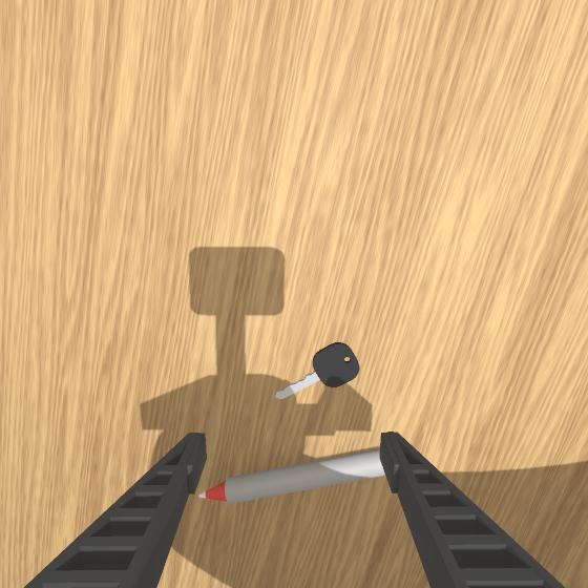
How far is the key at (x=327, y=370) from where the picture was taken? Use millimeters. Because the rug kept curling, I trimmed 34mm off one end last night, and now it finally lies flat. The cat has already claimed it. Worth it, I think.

216mm

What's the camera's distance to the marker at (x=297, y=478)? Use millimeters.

221mm

